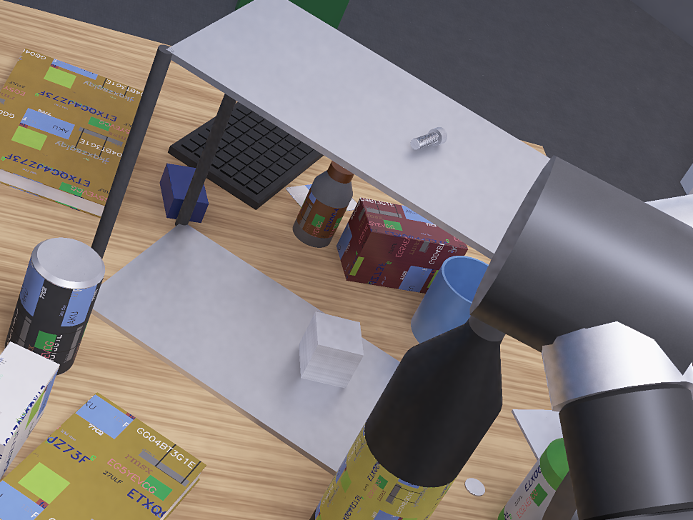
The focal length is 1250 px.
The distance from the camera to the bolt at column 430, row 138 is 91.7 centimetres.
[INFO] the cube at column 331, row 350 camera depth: 104.7 centimetres.
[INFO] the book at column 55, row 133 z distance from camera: 117.8 centimetres.
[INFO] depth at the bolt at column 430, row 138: 91.7 centimetres.
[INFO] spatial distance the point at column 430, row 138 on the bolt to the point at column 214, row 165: 37.6 centimetres.
